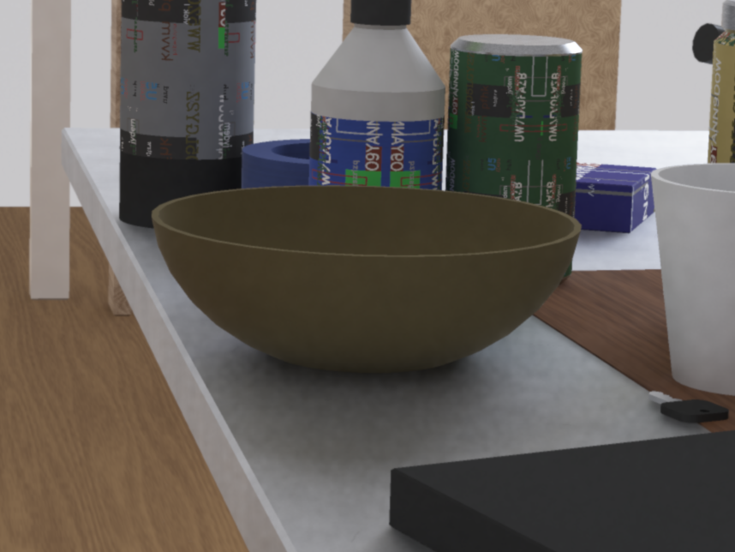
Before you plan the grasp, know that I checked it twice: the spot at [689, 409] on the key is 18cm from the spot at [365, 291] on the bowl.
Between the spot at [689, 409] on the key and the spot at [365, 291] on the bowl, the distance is 18cm.
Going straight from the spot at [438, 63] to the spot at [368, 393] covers 348.8cm.
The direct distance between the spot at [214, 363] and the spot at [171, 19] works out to 46.6cm.
